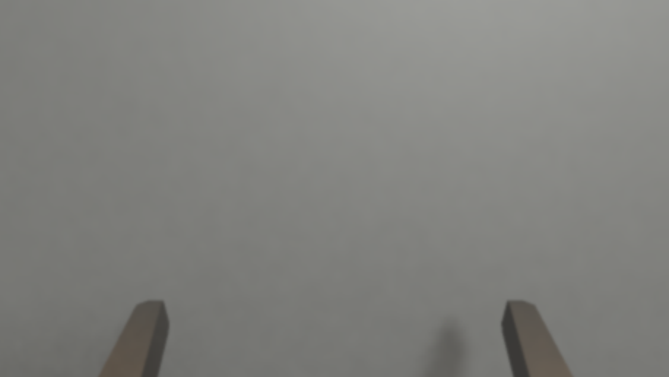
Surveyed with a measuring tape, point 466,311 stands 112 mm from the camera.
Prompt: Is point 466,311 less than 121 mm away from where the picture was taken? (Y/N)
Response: Y.

